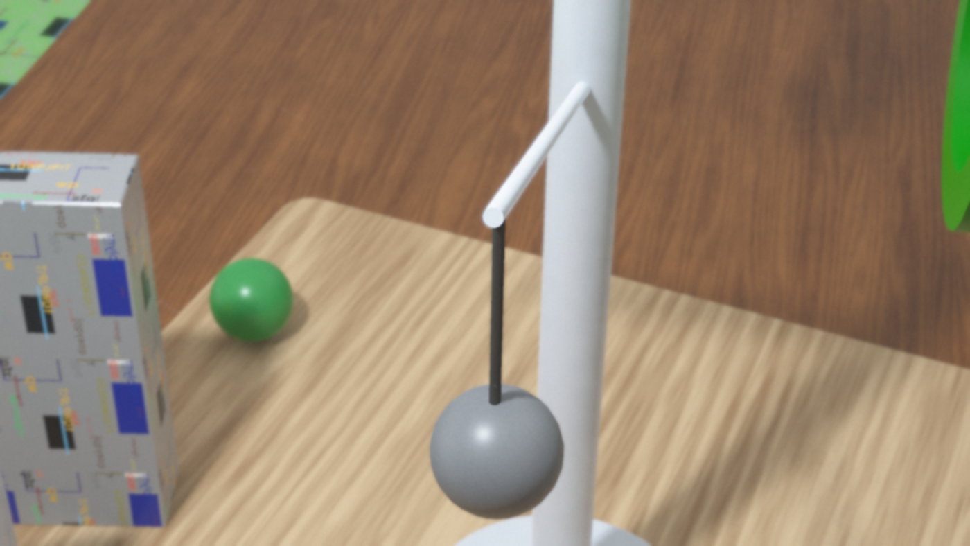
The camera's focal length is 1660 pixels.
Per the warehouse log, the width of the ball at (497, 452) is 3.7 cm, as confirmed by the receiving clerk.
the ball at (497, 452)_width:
3.7 cm
